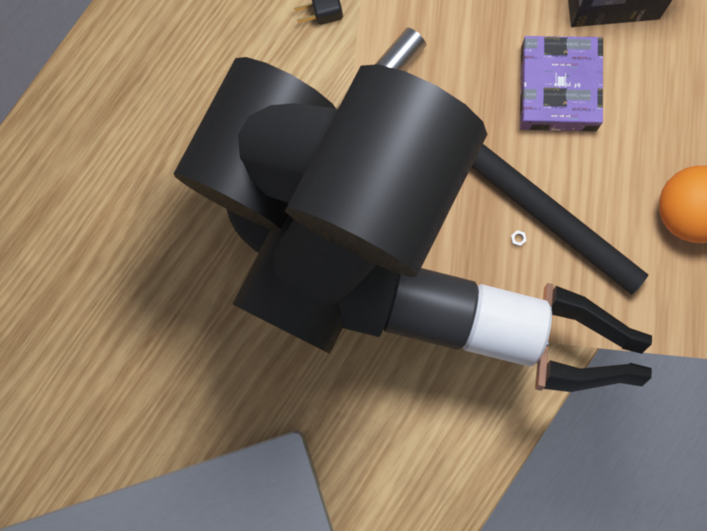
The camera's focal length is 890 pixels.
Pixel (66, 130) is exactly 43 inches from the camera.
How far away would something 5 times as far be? 215 inches
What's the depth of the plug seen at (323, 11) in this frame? ~41.8 inches
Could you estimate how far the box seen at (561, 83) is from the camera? ~40.3 inches
